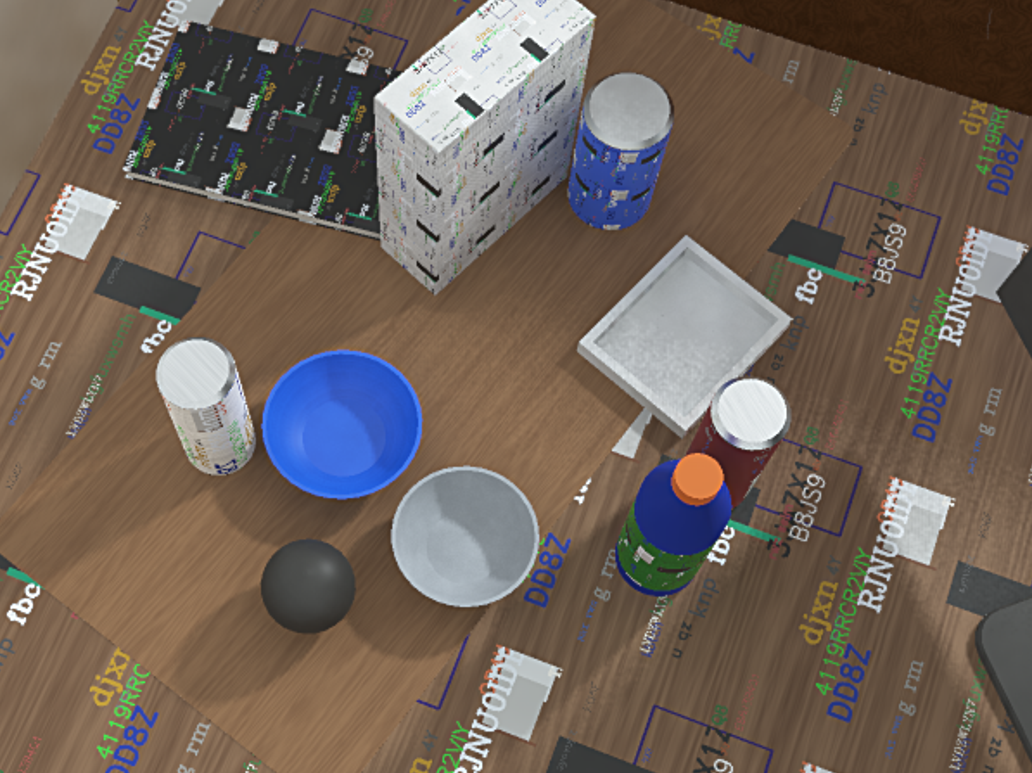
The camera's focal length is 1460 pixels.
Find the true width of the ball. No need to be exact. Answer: about 0.06 m
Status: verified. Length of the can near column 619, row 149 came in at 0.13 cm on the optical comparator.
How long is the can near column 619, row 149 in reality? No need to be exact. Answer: 0.13 cm can't be right. It looks like about 0.13 m.
